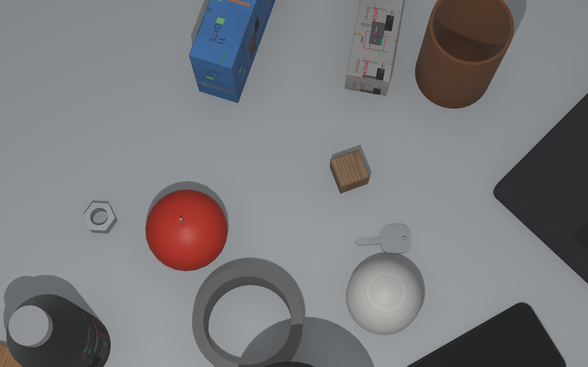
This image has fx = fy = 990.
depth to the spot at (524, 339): 0.88 metres
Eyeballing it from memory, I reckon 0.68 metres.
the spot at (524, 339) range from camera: 0.88 metres
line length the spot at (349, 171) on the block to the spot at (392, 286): 0.12 metres
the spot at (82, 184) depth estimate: 0.93 metres
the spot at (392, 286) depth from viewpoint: 0.84 metres
